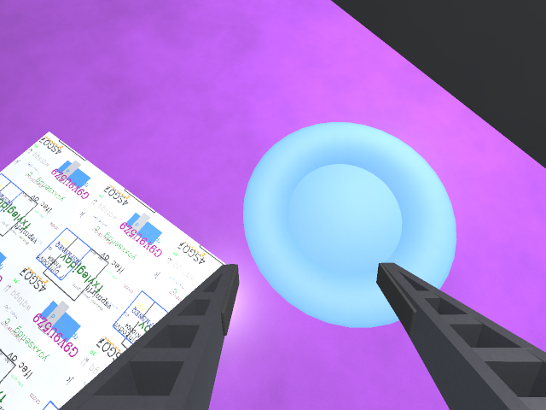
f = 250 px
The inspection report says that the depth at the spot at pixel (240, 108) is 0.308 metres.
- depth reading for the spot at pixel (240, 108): 0.308 metres.
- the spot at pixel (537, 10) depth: 0.272 metres.
